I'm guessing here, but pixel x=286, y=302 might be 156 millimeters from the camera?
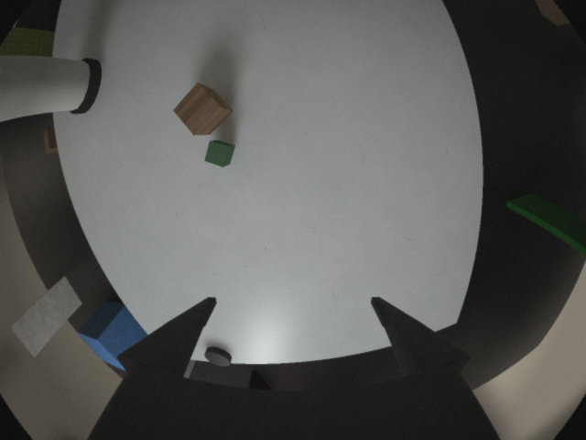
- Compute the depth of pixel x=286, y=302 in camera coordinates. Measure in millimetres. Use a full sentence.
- In camera coordinates, pixel x=286, y=302 has a depth of 276 millimeters.
